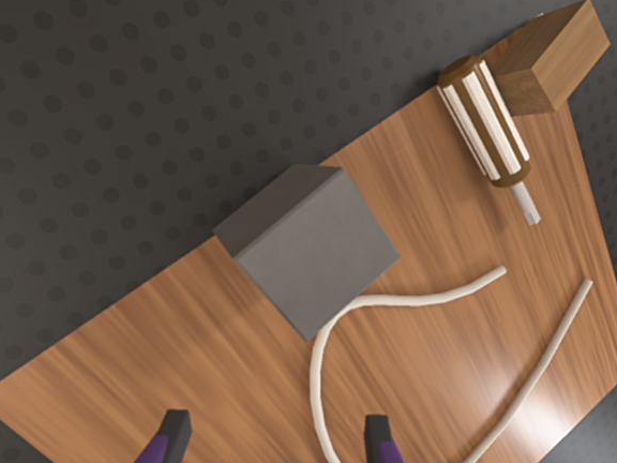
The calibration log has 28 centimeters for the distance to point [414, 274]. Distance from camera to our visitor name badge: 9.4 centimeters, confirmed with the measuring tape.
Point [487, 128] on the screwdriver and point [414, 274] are 10.8 centimeters apart.
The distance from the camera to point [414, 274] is 28 centimeters.
